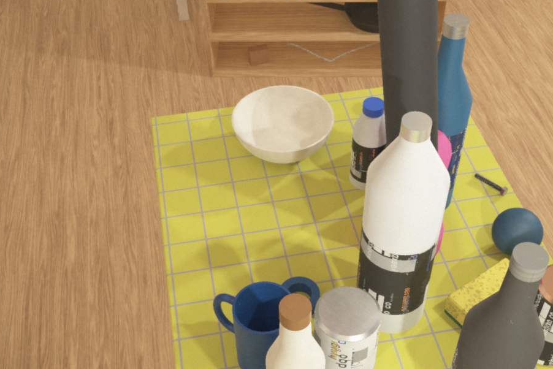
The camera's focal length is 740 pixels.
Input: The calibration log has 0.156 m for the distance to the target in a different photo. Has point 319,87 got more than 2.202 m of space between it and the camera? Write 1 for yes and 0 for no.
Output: 1
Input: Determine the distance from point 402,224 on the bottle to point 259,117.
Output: Roughly 0.466 m
